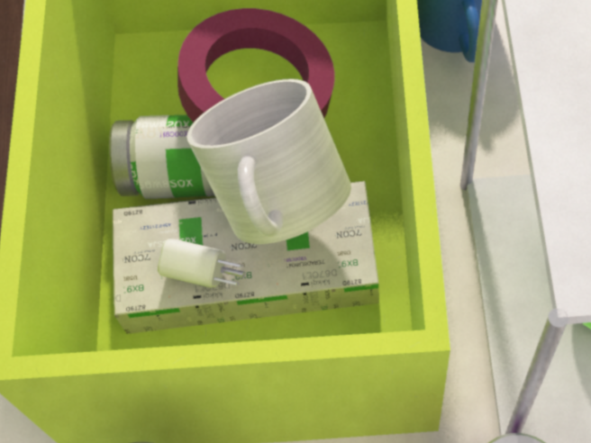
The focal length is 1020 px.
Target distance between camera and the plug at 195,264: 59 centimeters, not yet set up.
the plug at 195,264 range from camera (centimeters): 72.2
